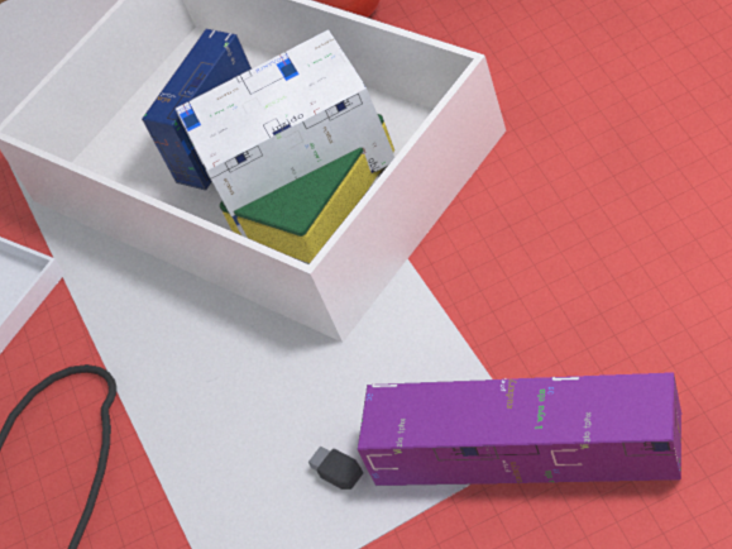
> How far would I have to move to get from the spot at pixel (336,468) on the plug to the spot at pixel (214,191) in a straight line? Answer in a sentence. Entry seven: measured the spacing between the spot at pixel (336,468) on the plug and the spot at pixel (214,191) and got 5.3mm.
It looks closer to 271mm, so I'd double-check that 5.3mm.
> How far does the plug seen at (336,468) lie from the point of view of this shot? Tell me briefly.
About 965mm.
